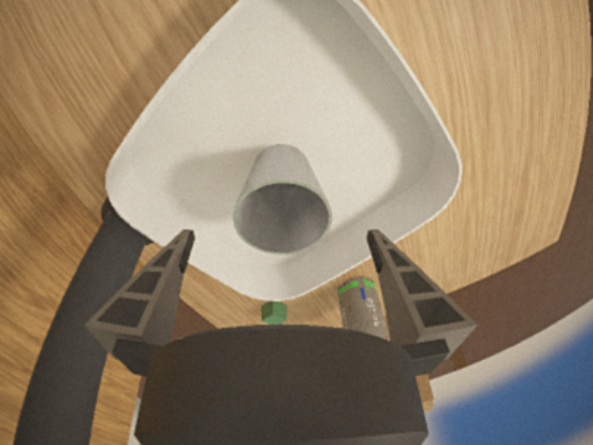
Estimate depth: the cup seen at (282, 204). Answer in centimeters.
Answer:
about 32.4 cm
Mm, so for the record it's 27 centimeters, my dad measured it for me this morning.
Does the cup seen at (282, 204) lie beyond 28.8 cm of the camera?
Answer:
no
